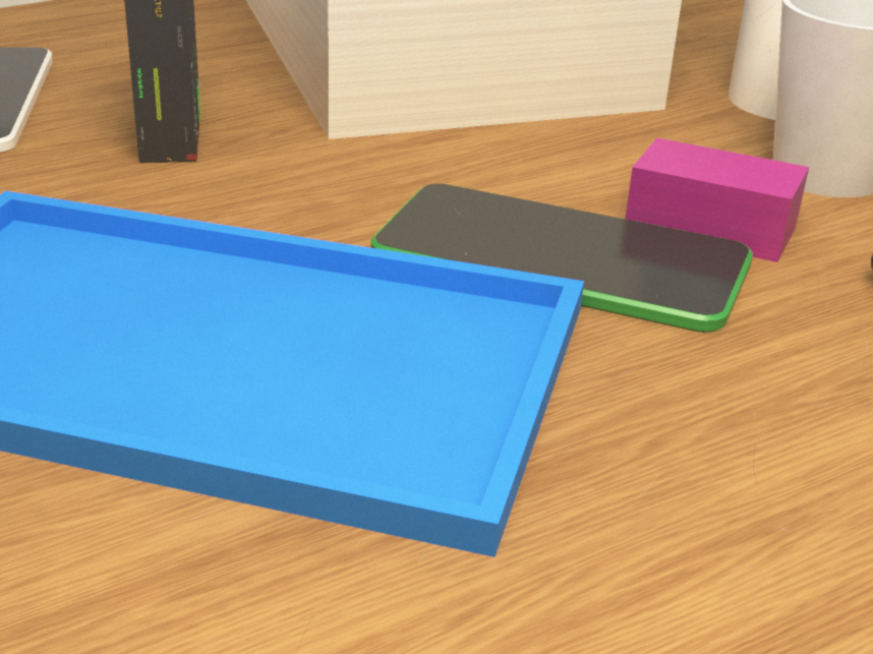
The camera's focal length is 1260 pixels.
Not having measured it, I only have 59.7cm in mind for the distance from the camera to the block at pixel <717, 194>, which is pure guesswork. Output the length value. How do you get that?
Depth: about 57.8 cm
Opposite edges: (630, 178), (797, 215)
Span in pixels = sqrt((797 - 630)^2 + (215 - 178)^2) = 171 px
Physical span = depth * span in pixels / focal length = 57.8 * 171 / 1260 = 7.8 cm
